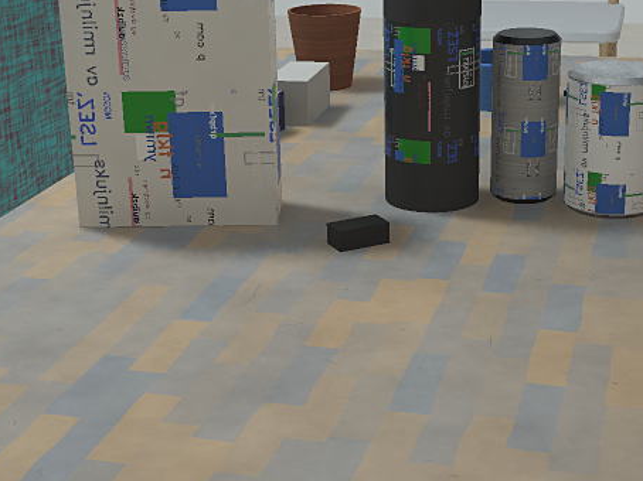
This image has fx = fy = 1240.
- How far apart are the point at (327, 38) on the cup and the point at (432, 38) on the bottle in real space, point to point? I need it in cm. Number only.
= 44
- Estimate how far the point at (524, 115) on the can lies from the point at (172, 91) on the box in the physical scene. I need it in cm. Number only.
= 27
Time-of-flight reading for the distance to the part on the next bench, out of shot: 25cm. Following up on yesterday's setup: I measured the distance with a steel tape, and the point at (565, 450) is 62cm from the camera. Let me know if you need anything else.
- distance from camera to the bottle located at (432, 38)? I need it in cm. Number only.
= 93
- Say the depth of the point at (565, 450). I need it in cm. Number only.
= 62
